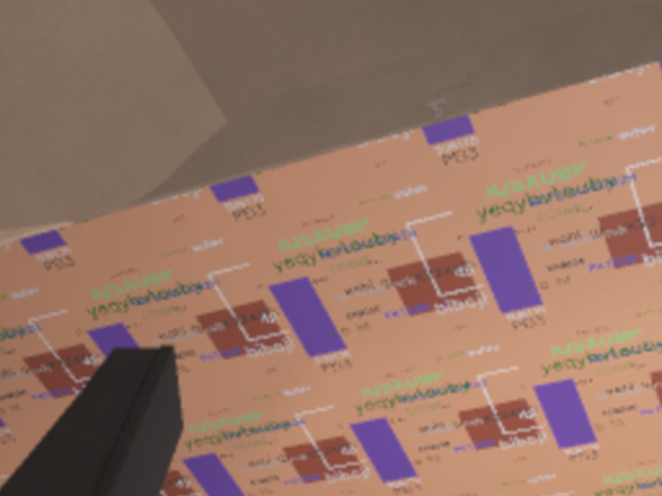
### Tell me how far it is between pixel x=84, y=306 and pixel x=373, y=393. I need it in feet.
~1.5 feet.

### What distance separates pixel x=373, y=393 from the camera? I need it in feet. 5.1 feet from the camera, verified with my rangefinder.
5.1 feet.

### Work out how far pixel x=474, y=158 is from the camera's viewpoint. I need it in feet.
~4.1 feet.

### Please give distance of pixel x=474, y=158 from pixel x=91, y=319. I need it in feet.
~2.2 feet.

